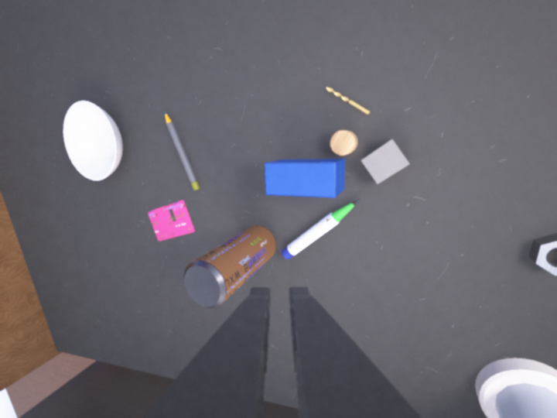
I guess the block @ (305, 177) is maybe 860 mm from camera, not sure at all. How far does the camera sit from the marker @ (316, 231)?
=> Maybe 343 mm.
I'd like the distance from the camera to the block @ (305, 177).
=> It's about 290 mm away.
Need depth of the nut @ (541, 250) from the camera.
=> Looks like 258 mm.
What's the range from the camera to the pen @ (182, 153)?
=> Maybe 406 mm.
